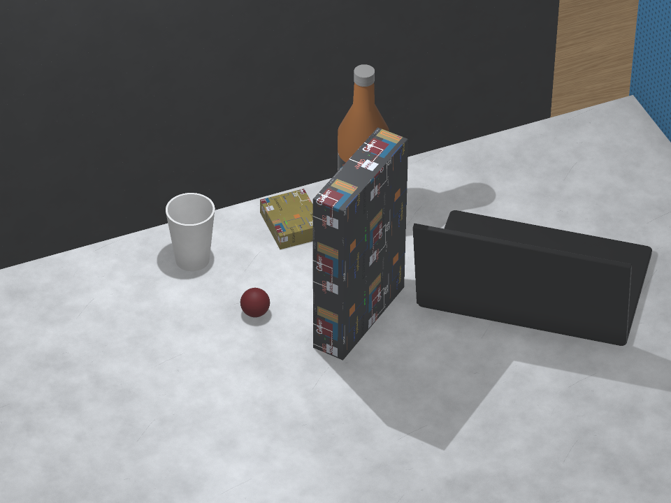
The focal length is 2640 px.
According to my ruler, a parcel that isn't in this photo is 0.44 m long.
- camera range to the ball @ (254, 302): 3.84 m
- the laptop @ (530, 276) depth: 3.74 m
